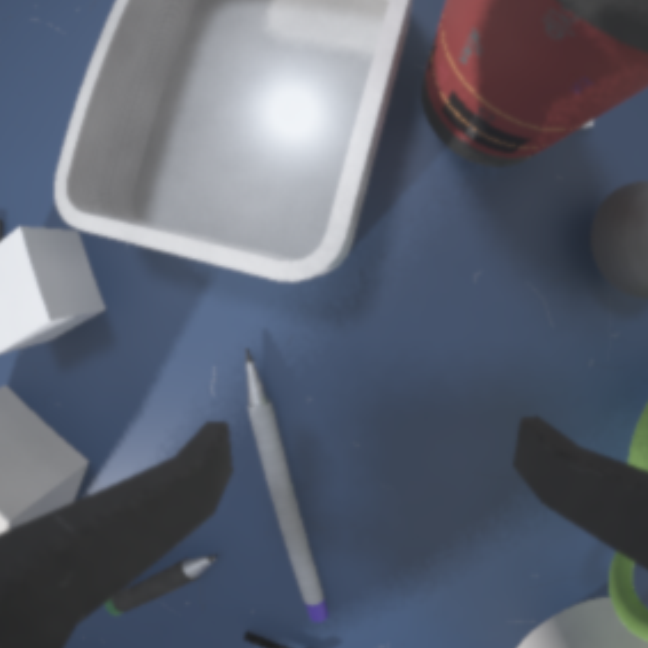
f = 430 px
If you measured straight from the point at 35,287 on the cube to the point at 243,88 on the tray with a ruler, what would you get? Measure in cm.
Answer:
Approximately 10 cm.
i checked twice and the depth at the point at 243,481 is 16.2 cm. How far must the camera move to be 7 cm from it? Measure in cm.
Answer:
Going by the figure you gave, it's 9.2 cm.
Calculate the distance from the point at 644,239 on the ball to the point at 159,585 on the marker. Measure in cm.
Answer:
Straight line: 23.2 cm.
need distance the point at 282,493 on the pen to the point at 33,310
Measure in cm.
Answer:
11 cm
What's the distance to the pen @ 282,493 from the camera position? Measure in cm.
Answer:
15.2 cm from the camera.
